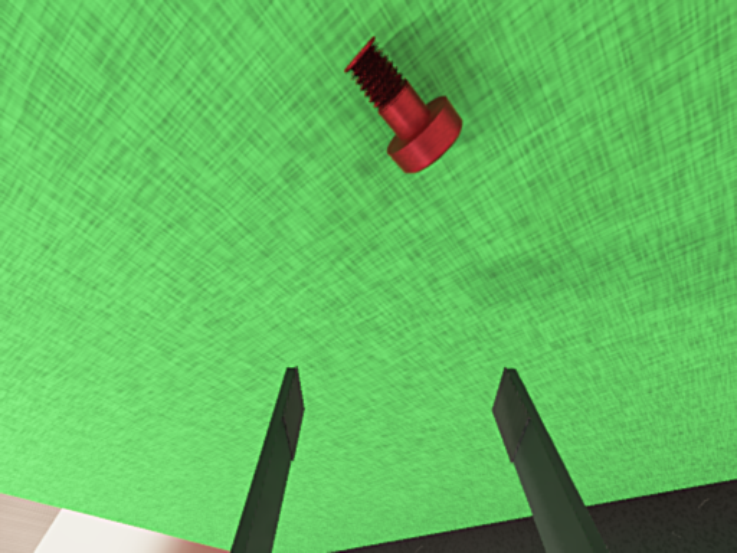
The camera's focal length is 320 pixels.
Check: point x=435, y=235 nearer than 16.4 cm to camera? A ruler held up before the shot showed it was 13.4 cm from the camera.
Yes

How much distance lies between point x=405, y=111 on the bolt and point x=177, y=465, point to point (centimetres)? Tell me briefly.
34.5 cm

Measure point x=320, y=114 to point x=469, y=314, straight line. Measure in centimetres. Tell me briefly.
11.4 cm

